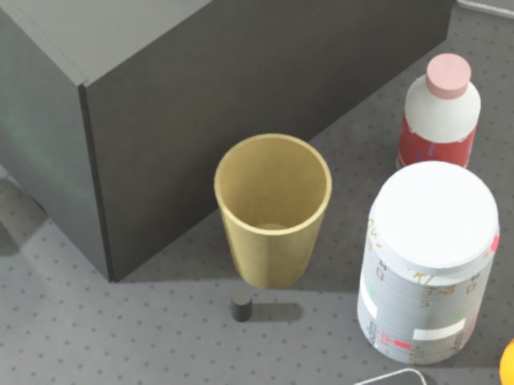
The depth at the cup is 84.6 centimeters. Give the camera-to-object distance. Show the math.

Distance from the camera ≈ 84.6 cm (given)
Answer: 84.6 cm
